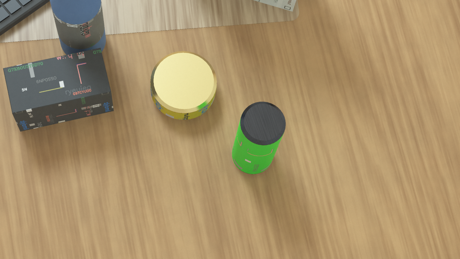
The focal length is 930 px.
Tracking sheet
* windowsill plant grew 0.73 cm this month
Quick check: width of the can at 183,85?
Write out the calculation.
Depth ≈ 118.7 cm
Edge pixels: (150, 83), (216, 87)
Apparent span = √((216 - 150)² + (87 - 83)²) = 66 px
True span = depth × apparent span / focal length = 118.7 × 66 / 930 = 8.4 cm
